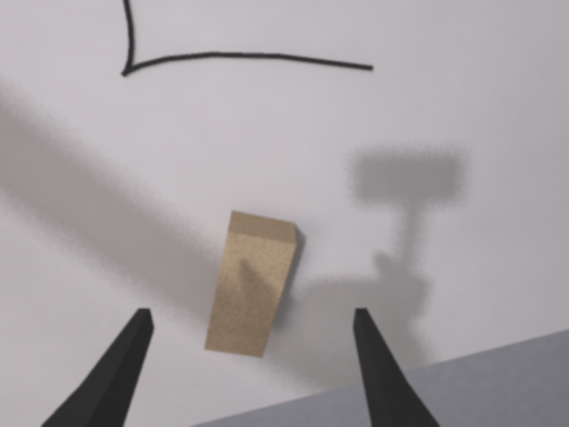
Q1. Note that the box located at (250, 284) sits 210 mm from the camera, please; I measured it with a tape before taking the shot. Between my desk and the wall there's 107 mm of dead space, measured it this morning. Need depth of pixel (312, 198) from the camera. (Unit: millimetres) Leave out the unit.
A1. 216

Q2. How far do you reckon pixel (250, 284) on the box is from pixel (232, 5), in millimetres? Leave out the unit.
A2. 142

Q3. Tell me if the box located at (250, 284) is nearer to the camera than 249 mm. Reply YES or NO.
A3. YES

